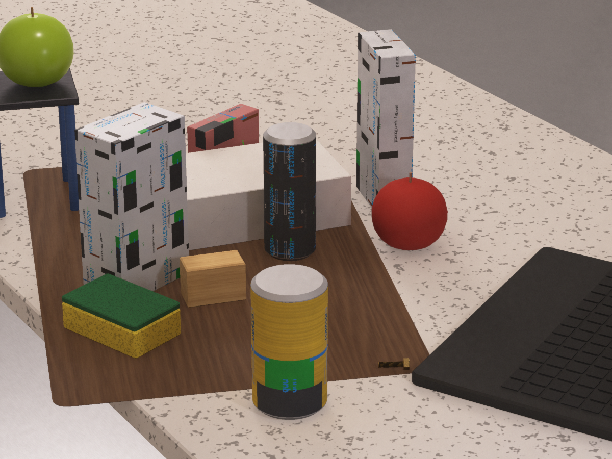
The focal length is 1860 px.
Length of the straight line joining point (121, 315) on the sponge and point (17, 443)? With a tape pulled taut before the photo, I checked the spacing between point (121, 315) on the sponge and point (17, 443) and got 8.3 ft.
No need to estimate: it's 8.3 ft.
